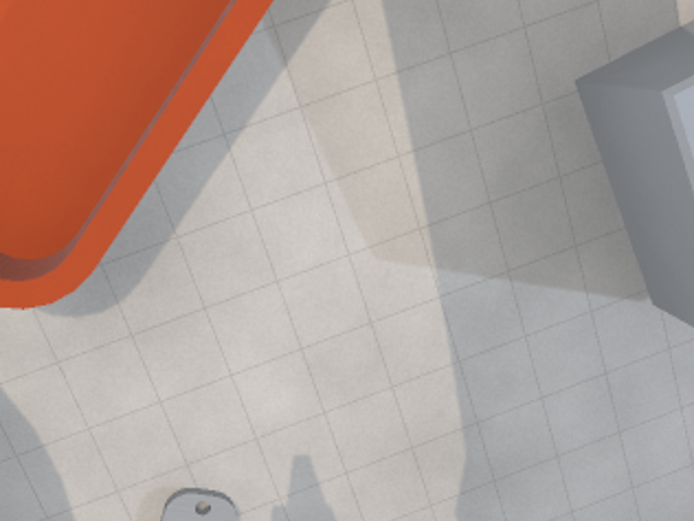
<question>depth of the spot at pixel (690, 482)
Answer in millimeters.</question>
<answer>264mm</answer>
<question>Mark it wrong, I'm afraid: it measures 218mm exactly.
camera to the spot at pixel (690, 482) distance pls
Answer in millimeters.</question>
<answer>218mm</answer>
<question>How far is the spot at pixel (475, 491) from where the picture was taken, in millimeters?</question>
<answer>207mm</answer>
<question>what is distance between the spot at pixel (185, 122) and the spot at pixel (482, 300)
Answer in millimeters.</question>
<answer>76mm</answer>
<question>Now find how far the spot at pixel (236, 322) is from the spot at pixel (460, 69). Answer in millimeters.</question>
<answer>67mm</answer>
